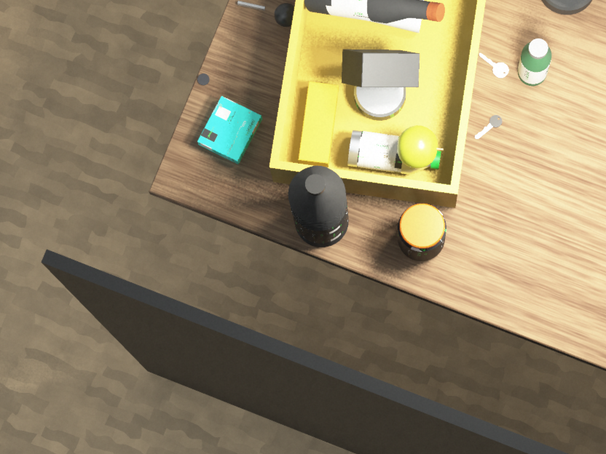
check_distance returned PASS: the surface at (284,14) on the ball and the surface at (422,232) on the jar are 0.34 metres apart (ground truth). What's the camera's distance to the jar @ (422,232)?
2.68 metres

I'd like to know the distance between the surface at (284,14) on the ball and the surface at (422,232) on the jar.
0.34 metres

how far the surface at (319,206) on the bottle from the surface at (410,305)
0.86 metres

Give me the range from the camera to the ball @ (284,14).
2.8 metres

